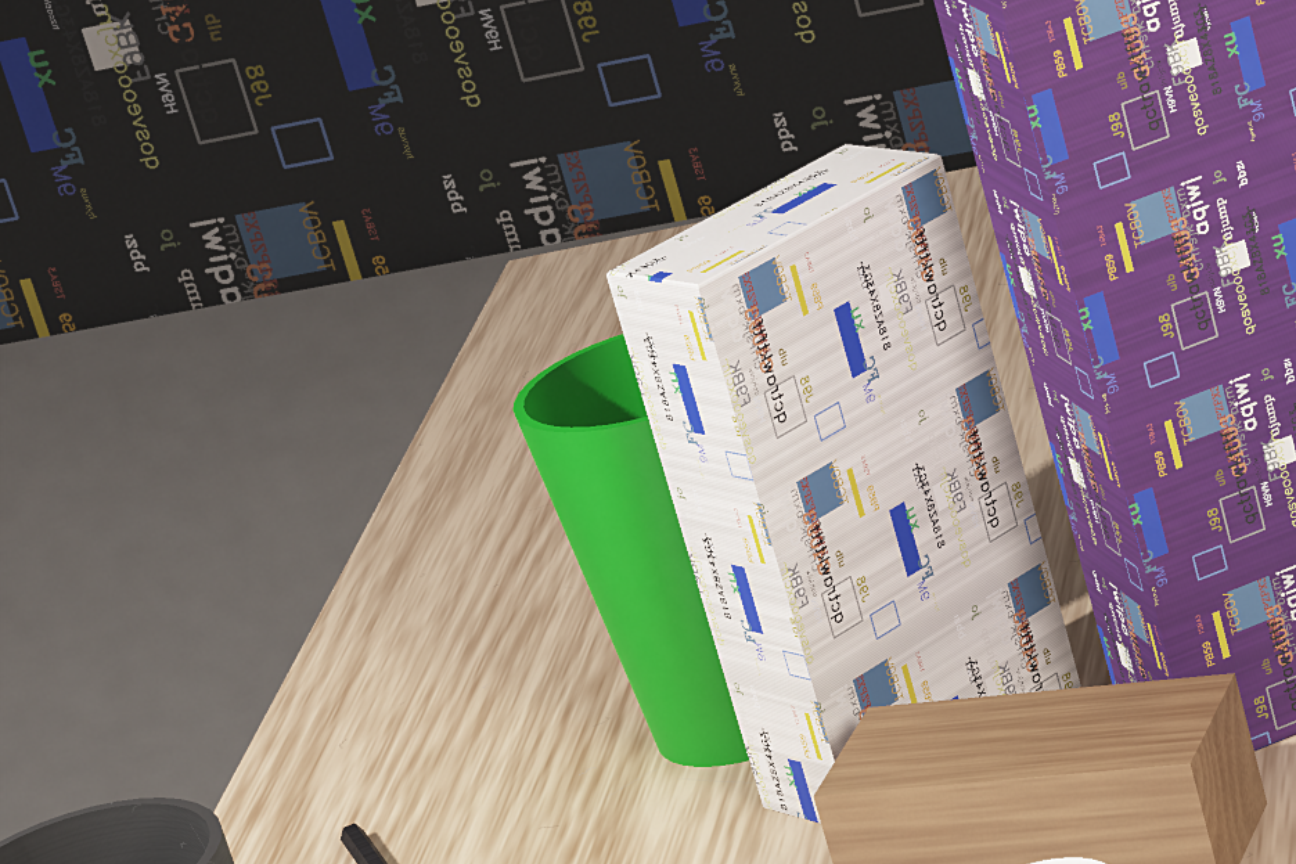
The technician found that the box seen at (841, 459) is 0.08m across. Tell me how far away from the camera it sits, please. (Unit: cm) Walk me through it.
Real size ≈ 8.0 cm (your figure)
Edge pixels: (682, 528), (1013, 430)
Size in pixels = √((1013 − 682)² + (528 − 430)²) = 345 px
Focal length ≈ 4710 px
Distance from the camera = focal length × real size / size in pixels = 4710 × 8.0 / 345 = 109.2 cm
